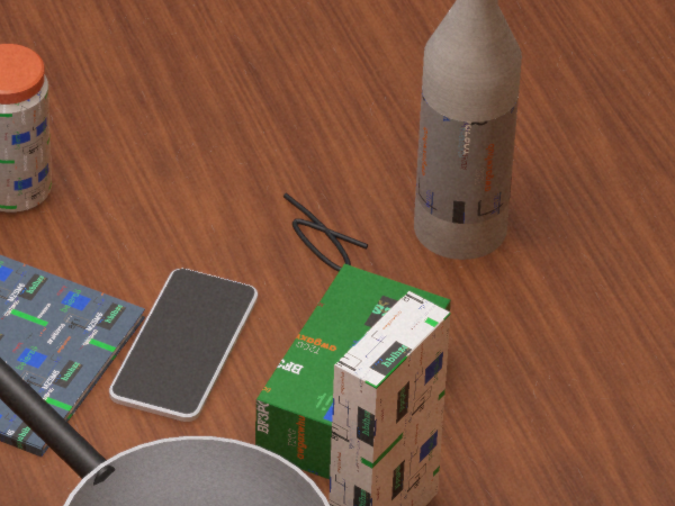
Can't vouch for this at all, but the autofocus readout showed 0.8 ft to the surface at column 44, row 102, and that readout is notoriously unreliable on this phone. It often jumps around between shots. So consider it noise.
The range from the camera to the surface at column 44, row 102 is 9.3 ft.
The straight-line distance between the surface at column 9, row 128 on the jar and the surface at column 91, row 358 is 0.7 ft.
